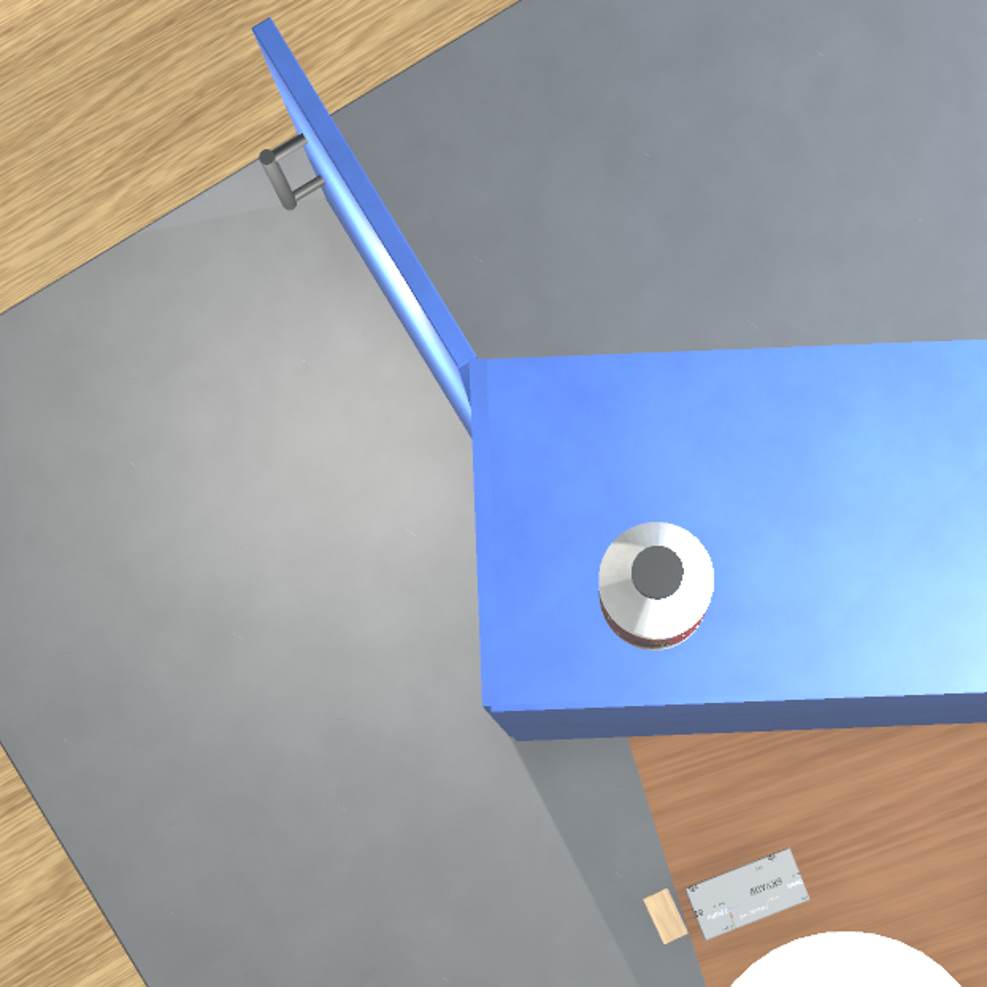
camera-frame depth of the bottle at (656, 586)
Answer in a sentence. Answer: The distance from the camera to the bottle at (656, 586) is 1.77 metres.
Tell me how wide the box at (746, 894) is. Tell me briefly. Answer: The box at (746, 894) has a width of 0.04 metres.
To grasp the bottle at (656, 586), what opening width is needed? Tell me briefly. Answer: Edge to edge, the bottle at (656, 586) spans 0.07 metres.
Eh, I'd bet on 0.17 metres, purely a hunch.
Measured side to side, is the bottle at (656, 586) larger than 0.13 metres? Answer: Nope.
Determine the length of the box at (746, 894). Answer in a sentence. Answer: The overall length of the box at (746, 894) works out to 0.09 metres.
